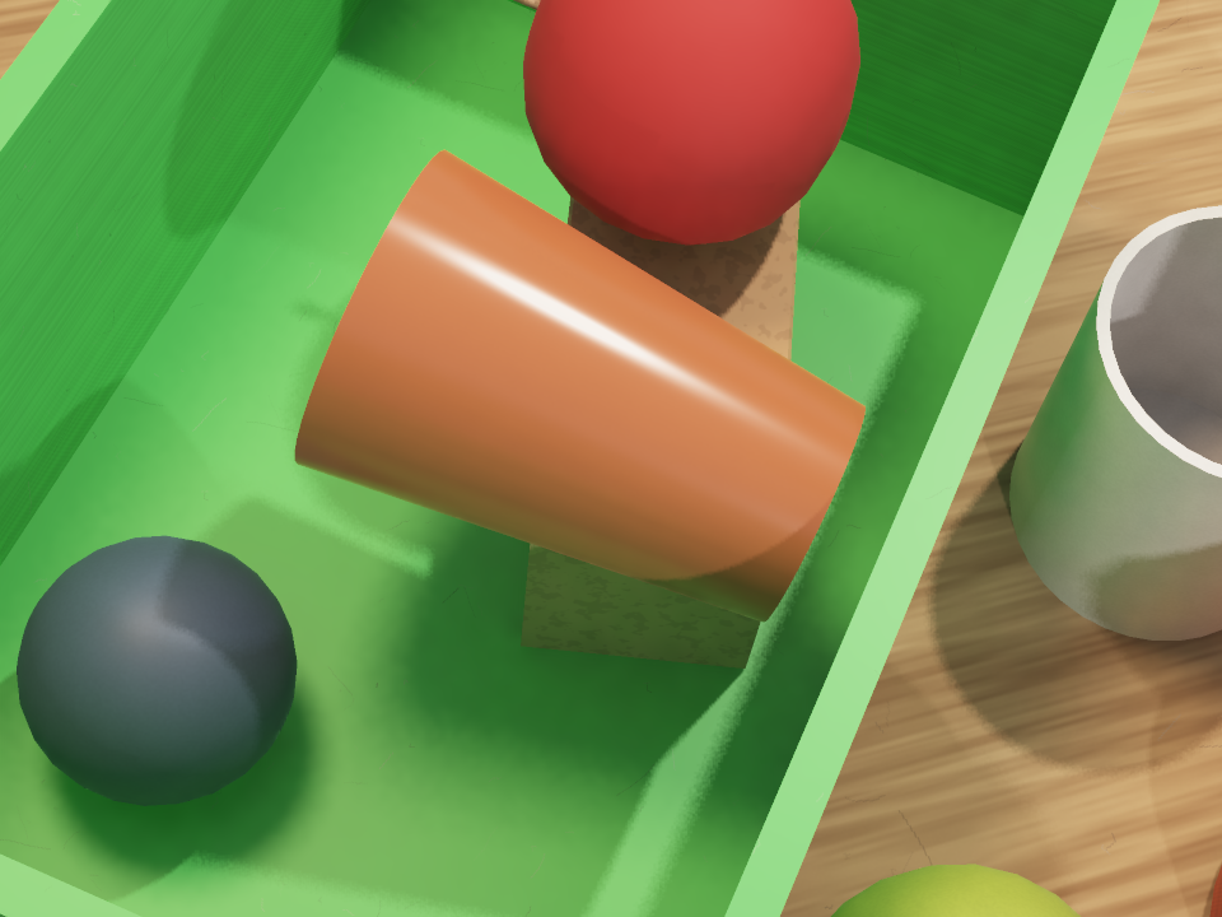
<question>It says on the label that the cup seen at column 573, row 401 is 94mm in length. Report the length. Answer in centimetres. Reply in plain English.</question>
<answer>According to the information above, 9.4 cm.</answer>
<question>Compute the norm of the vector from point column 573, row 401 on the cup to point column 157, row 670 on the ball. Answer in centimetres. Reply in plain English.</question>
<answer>Straight line: 10.1 cm.</answer>
